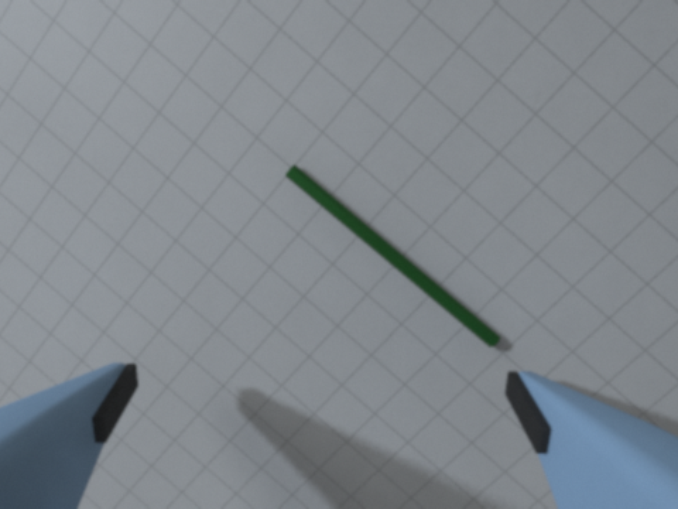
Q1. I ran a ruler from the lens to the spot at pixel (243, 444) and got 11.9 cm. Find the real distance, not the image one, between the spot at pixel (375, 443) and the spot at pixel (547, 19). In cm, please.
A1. 8.2

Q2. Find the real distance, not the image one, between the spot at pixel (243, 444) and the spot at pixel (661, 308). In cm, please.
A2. 8.3

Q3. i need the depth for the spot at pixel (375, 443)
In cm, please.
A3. 11.5

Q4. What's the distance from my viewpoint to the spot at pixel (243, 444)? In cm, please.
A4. 11.9

